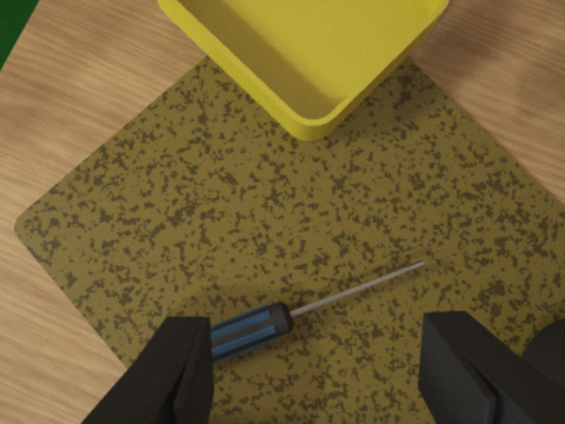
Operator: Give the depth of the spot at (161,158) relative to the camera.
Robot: ~24.6 cm
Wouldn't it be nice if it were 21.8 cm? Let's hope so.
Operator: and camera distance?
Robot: ~24.6 cm
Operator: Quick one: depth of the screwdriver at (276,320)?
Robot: ~21.7 cm
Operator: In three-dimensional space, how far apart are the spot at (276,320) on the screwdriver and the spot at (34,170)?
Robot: ~16.6 cm
